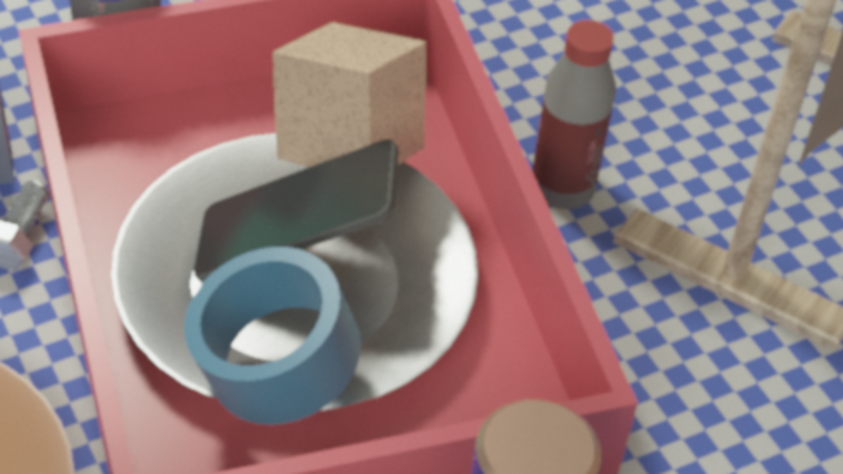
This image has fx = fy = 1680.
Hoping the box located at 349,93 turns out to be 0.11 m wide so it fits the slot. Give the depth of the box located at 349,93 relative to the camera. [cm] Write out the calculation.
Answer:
Real size ≈ 9.9 cm
Endpoints: (275, 94), (424, 94)
Size in pixels = 424 - 275 = 149 px
Depth = focal length * real size / size in pixels = 1680 * 9.9 / 149 = 111.6 cm
